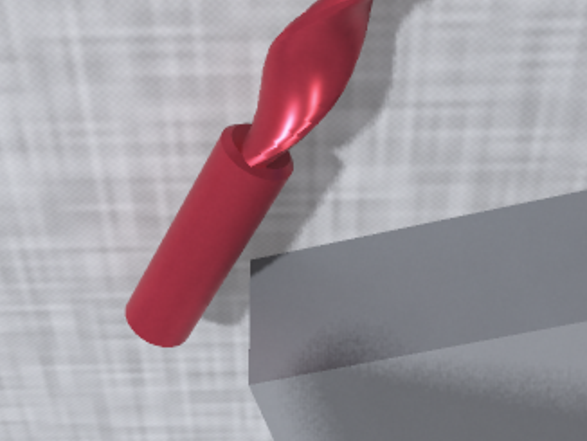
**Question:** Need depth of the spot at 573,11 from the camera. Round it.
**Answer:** 14 cm

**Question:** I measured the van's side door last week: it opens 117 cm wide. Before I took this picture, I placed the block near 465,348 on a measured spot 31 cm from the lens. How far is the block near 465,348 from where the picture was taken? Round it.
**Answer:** 31 cm

